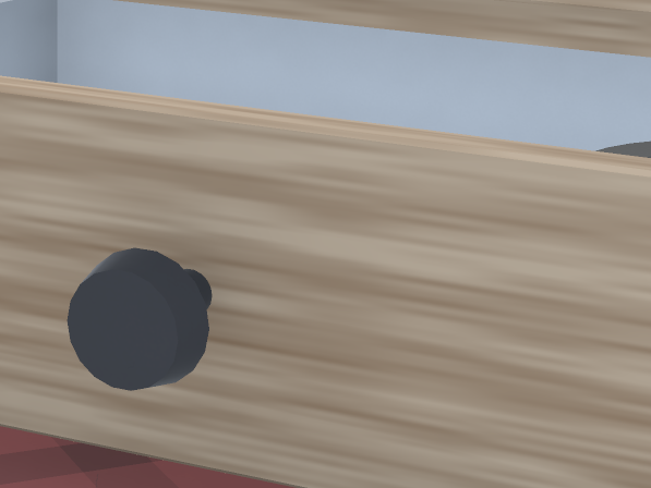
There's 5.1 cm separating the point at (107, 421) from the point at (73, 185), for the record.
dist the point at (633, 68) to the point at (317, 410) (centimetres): 21.5
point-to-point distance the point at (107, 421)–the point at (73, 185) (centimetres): 5.1
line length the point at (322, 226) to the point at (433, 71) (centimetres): 21.8
